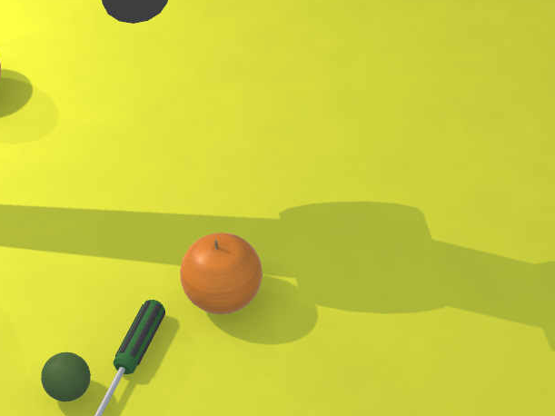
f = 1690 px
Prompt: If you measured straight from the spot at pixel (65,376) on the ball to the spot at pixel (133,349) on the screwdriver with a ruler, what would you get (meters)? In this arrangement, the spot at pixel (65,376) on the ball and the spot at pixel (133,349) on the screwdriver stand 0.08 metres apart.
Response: 0.08 metres.

